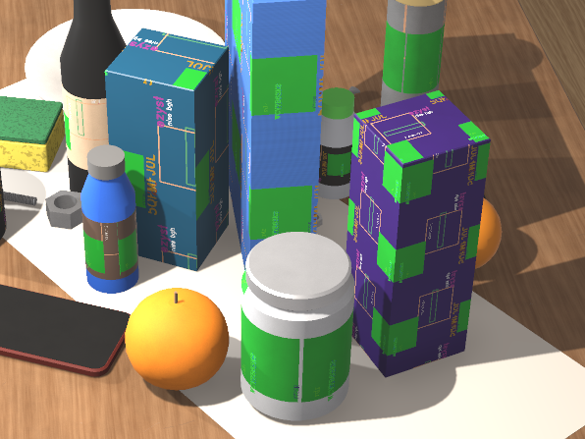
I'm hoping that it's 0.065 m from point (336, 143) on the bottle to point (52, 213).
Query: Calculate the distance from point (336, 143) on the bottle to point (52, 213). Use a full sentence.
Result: Measured point to point, point (336, 143) on the bottle and point (52, 213) are 0.254 m apart.
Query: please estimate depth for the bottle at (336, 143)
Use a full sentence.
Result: The bottle at (336, 143) is at a depth of 1.439 m.
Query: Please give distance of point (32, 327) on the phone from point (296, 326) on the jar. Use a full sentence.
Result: Measured point to point, point (32, 327) on the phone and point (296, 326) on the jar are 0.249 m apart.
